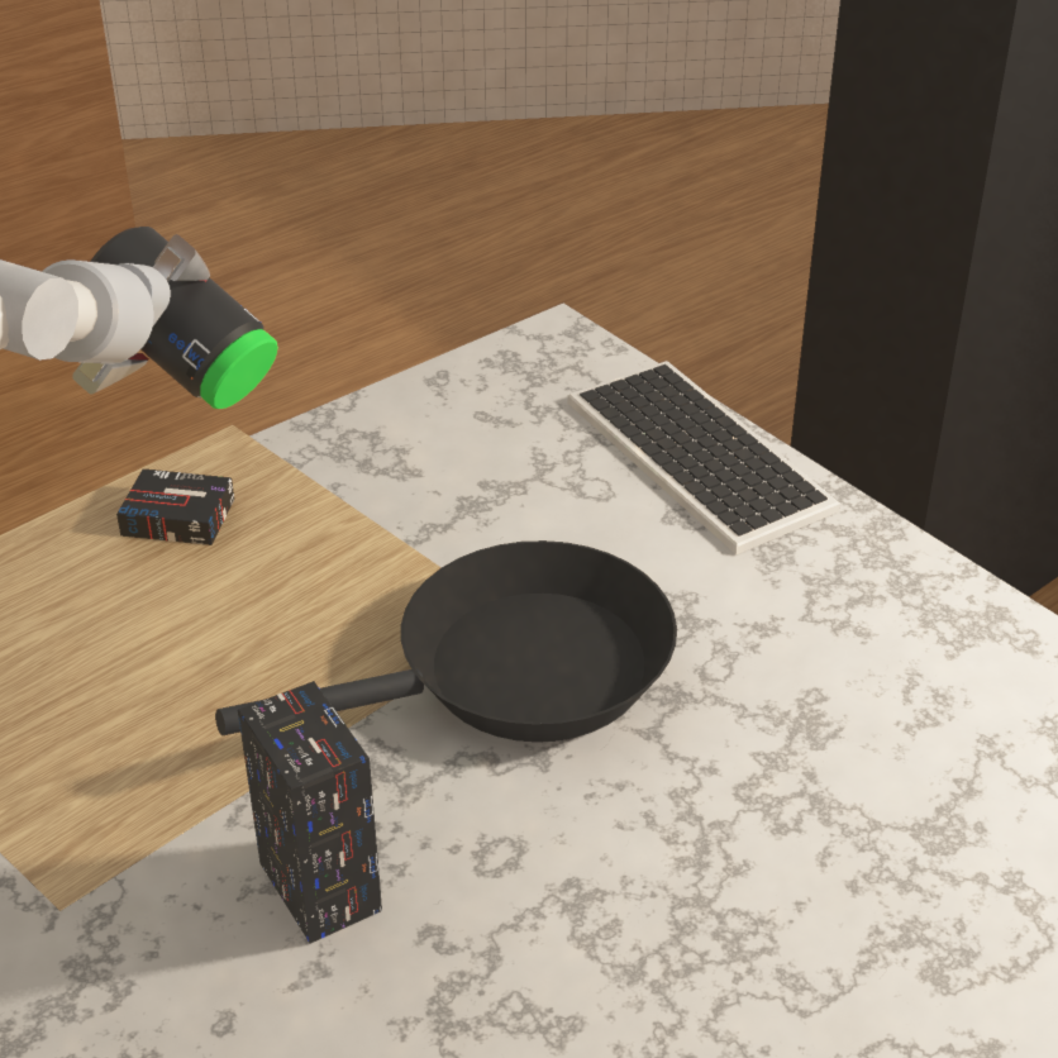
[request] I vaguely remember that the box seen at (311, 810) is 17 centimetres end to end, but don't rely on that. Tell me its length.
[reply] About 19 centimetres
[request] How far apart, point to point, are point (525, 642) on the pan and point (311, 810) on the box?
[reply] About 38 centimetres
